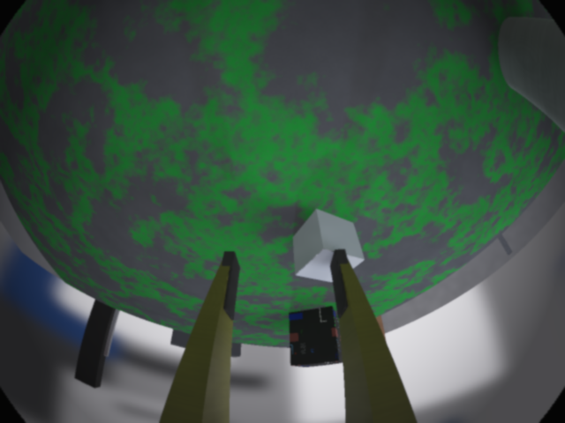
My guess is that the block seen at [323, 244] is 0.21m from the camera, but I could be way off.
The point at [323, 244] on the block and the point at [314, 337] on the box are 0.23m apart.
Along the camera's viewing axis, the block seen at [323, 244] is 0.132m out.
